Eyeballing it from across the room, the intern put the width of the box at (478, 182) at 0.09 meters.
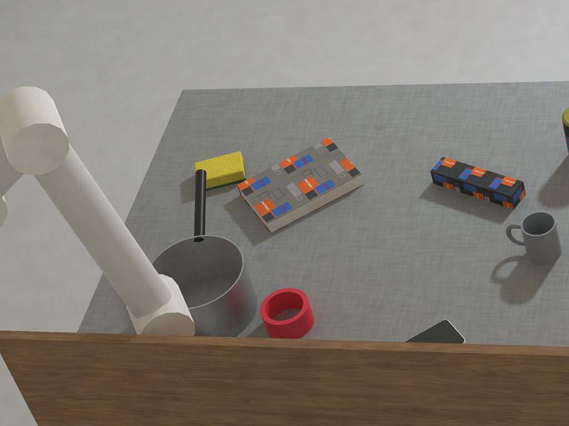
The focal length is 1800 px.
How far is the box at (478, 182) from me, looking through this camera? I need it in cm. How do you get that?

Physical size ≈ 5.8 cm
Edge pixels: (473, 196), (482, 169)
Apparent size = √((482 - 473)² + (196 - 169)²) = 28 px
Depth = focal length · physical size / apparent size = 1800 · 5.8 / 28 = 372.9 cm
